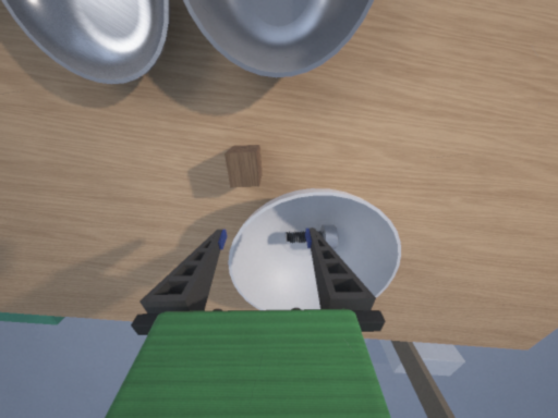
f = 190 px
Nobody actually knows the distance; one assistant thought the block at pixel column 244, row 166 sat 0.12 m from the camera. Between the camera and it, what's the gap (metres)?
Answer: Estimated at 0.18 m.
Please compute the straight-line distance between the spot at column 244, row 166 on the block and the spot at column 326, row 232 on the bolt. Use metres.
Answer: About 0.12 m.
